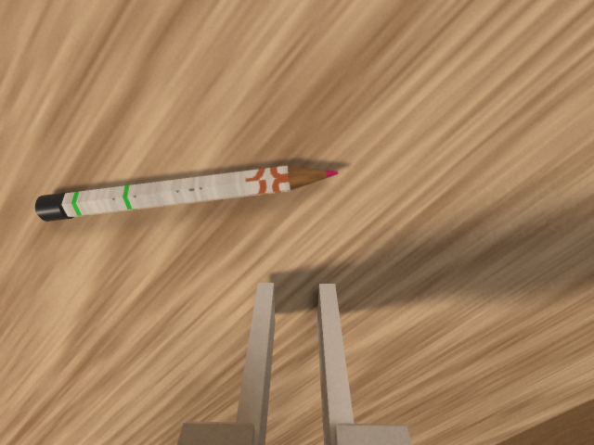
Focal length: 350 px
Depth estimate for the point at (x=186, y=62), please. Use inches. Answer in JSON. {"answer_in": 3.6}
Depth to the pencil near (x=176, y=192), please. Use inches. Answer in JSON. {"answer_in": 4}
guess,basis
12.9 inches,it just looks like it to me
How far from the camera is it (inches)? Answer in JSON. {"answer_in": 4}
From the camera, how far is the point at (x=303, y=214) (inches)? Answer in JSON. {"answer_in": 4.5}
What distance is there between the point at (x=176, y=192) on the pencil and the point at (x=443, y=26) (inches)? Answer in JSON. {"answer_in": 3.3}
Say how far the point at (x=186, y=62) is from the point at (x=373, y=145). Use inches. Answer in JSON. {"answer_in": 2.2}
